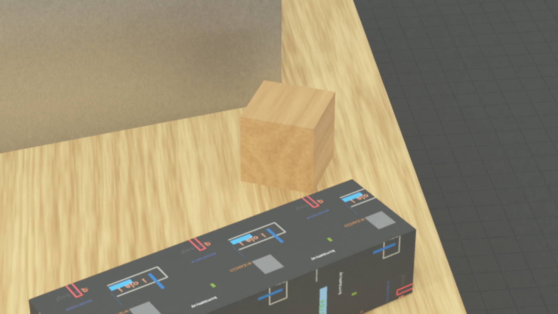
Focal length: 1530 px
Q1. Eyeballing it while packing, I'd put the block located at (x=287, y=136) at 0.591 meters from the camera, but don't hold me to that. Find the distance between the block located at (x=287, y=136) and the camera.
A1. Along the camera's viewing axis, the block located at (x=287, y=136) is 0.804 meters out.

